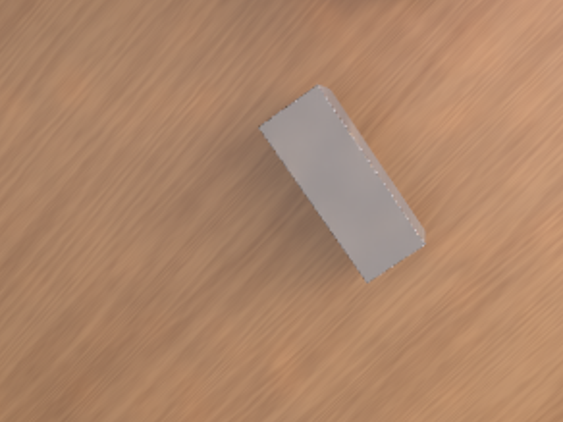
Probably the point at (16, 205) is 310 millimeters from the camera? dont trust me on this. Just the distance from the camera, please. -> 429 millimeters.
